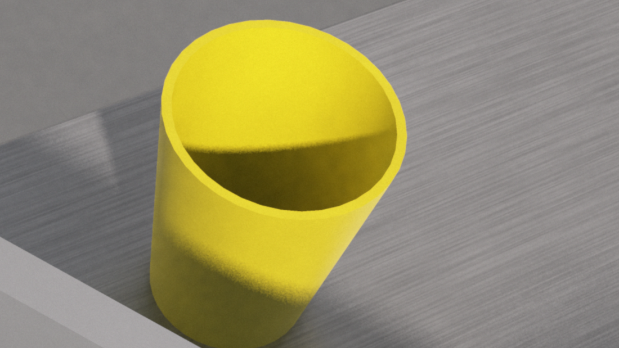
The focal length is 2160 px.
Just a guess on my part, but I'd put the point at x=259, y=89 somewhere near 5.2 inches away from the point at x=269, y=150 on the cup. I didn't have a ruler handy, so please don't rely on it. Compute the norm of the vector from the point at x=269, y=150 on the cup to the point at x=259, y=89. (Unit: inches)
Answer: Around 1.1 inches.
